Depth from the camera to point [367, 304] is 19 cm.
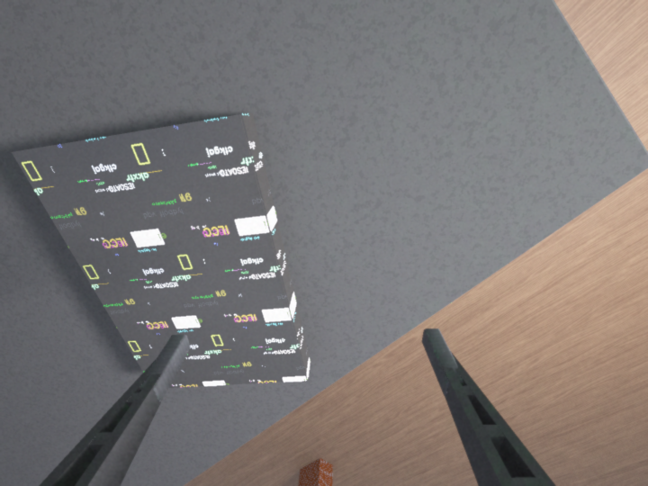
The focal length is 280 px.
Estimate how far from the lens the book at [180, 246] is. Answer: about 15.7 cm
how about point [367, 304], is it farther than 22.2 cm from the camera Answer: no
